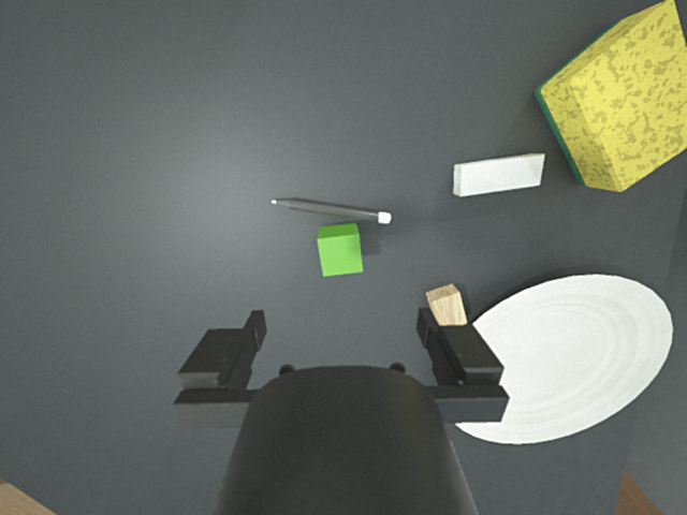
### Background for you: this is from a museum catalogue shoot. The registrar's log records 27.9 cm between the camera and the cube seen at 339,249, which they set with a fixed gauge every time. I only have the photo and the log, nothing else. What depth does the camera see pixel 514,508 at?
59.5 cm

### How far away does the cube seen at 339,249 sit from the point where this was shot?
27.9 cm

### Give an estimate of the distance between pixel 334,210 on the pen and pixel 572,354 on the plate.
43.5 cm

